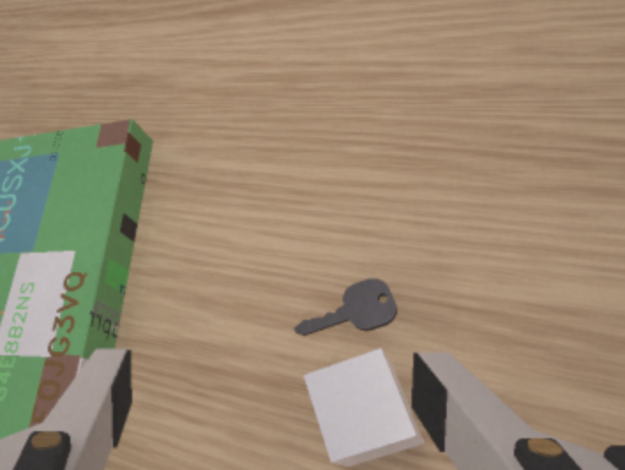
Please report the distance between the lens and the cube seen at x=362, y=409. ~20.4 cm
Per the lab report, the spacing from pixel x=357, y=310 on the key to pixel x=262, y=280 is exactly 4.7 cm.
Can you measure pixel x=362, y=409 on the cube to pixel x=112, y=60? ~27.4 cm
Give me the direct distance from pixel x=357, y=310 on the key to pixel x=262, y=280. 4.7 cm
